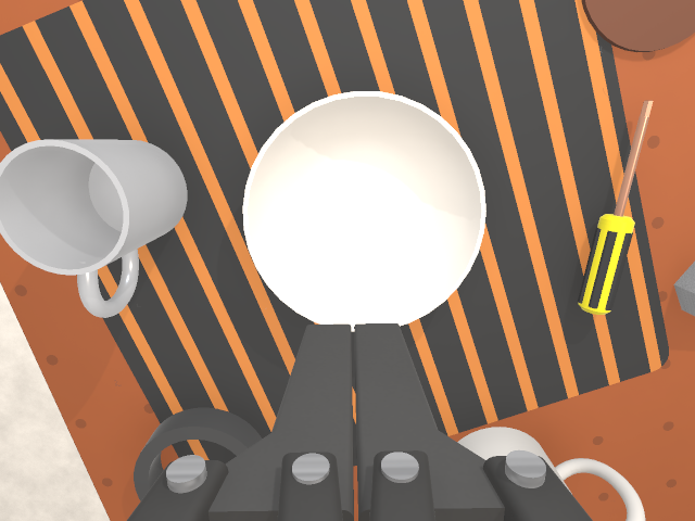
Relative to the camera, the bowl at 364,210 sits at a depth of 0.306 metres.
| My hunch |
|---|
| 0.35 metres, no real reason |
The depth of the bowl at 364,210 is 0.306 metres.
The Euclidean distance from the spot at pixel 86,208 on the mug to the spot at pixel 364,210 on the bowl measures 0.184 metres.
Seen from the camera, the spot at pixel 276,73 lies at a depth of 0.286 metres.
